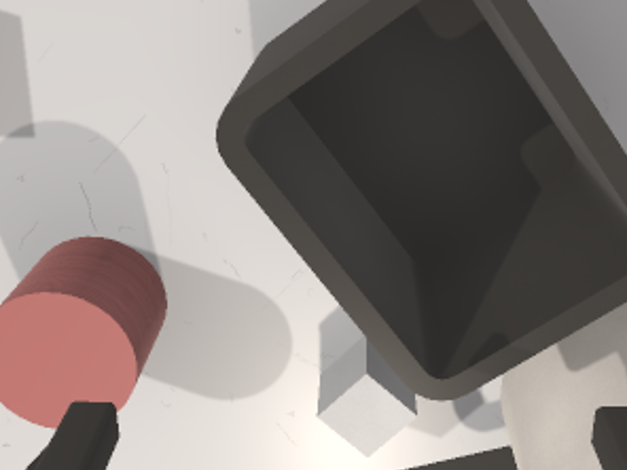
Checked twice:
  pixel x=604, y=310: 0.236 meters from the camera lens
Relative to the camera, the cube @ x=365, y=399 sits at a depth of 0.324 meters.
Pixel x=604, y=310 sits 0.236 meters from the camera.
